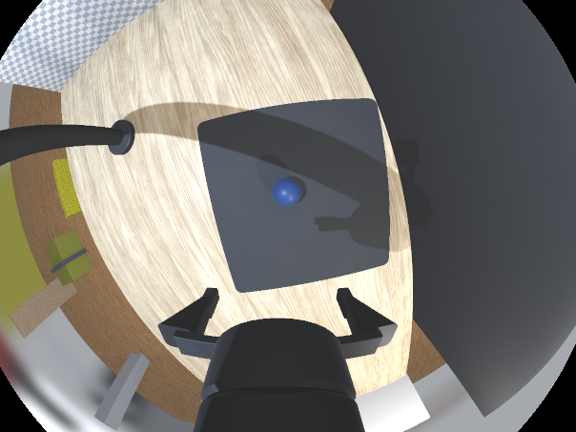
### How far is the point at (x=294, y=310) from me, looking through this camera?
19.6 inches.

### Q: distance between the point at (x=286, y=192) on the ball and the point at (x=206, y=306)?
10.6 inches.

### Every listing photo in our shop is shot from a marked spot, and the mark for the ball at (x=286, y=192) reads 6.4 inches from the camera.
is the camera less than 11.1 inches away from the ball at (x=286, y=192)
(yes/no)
Yes.

